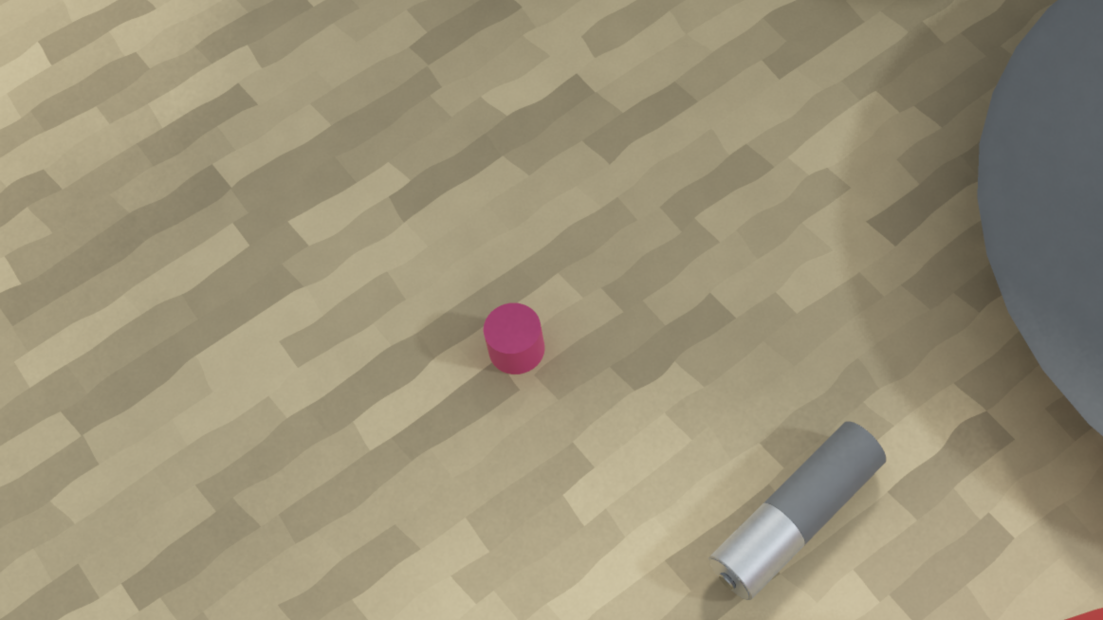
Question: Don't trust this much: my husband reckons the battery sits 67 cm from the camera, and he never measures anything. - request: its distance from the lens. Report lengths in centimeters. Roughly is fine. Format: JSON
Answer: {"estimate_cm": 39}

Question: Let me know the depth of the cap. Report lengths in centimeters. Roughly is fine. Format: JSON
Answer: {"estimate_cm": 42}

